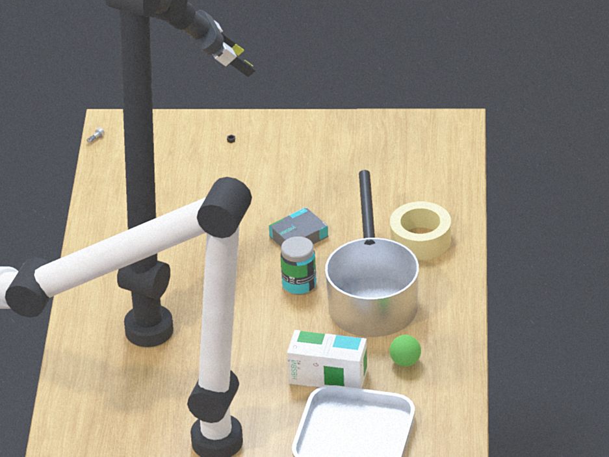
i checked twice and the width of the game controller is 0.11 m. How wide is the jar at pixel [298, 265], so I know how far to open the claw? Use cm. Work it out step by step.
Distance from the camera ≈ 504.1 cm
Edge pixels: (280, 266), (315, 264)
Size in the image = √((315 - 280)² + (266 - 264)²) = 35 px
Focal length ≈ 2740 px
Actual size = distance from the camera × size in the image / focal length = 504.1 × 35 / 2740 = 6.4 cm
